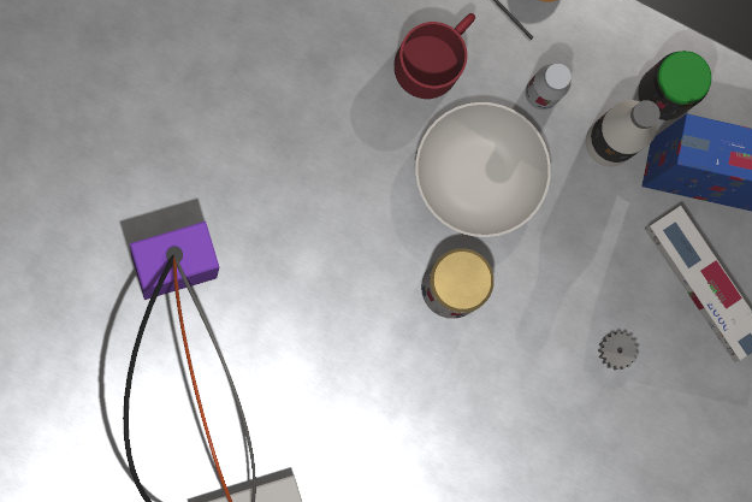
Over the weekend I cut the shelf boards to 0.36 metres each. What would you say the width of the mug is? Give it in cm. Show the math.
Distance from the camera ~ 298.9 cm
Edge pixels: (399, 46), (465, 59)
Size in pixels = sqrt((465 - 399)**2 + (59 - 46)**2) = 67 px
Focal length ~ 2480 px
Physical size = distance from the camera * size in pixels / focal length = 298.9 * 67 / 2480 = 8.1 cm
